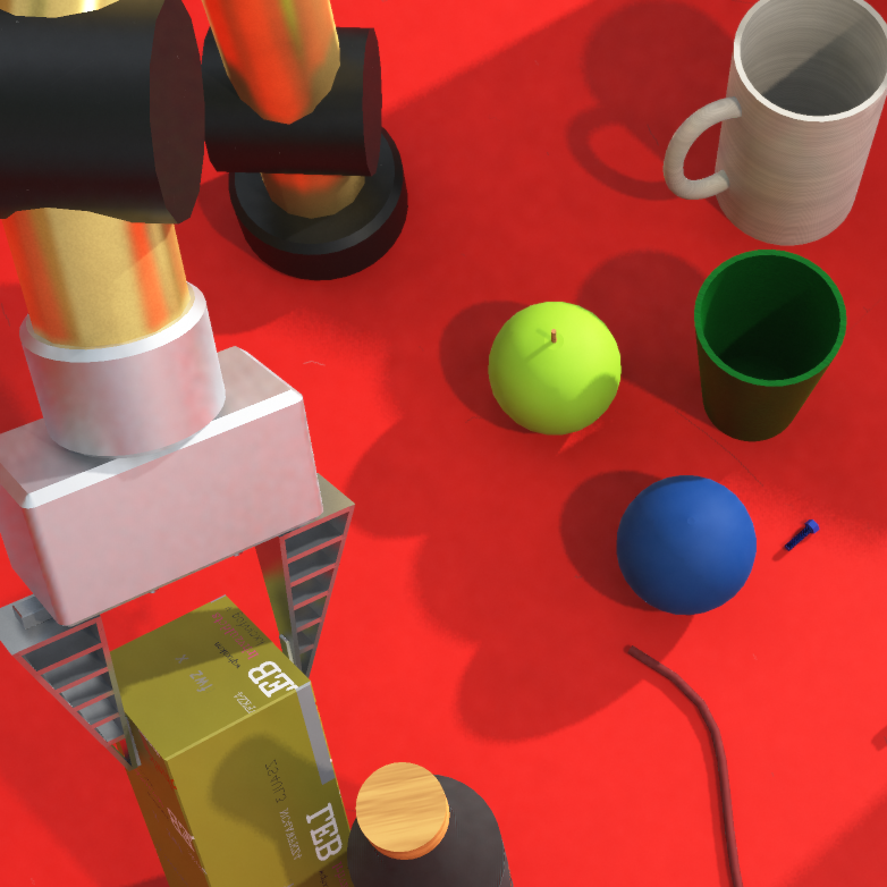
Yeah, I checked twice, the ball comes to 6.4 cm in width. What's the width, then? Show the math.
True span ≈ 6.4 cm, as given
So the width is 6.4 cm.
